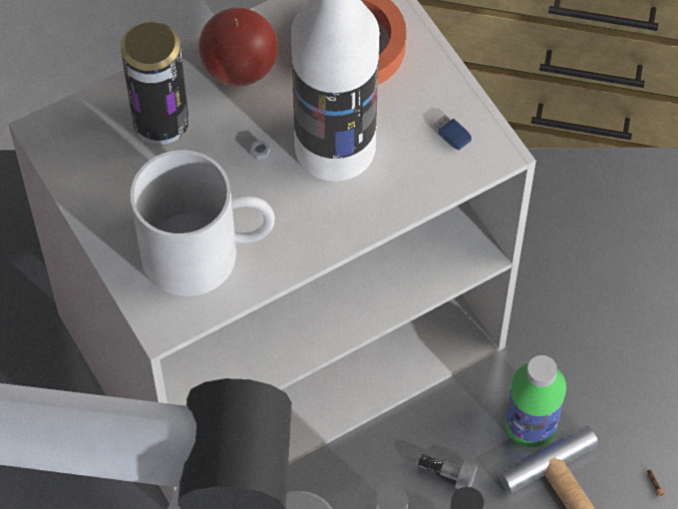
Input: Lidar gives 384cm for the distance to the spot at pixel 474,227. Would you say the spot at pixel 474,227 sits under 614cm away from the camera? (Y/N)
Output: Y
